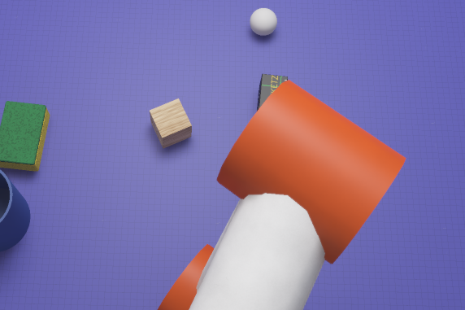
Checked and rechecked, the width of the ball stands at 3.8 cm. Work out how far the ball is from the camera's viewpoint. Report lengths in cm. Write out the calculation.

Real size = 3.8 cm (from the question)
Endpoints: (254, 31), (273, 12)
Apparent size = √((273 - 254)² + (31 - 12)²) = 27 px
Focal length ≈ 720 px
Distance = focal length × real size / apparent size = 720 × 3.8 / 27 = 101.3 cm
